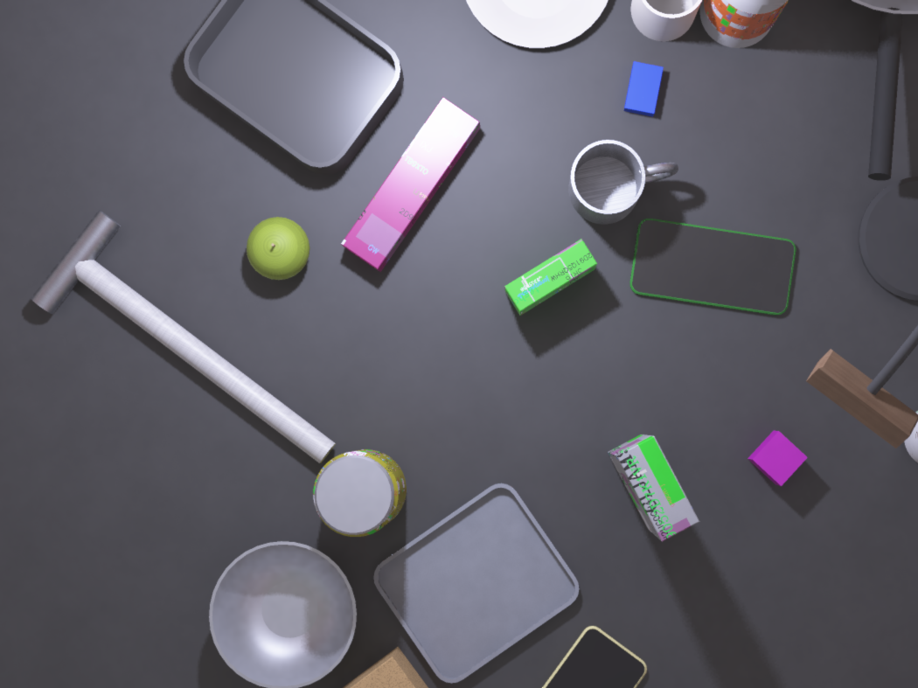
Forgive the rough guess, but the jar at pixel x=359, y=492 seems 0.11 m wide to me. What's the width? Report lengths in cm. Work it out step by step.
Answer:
Depth ≈ 164.4 cm
Opposite edges: (316, 507), (404, 478)
Size in the image = sqrt((404 - 316)^2 + (507 - 478)^2) = 93 px
Focal length ≈ 1770 px
Actual size = depth * size in the image / focal length = 164.4 * 93 / 1770 = 8.6 cm
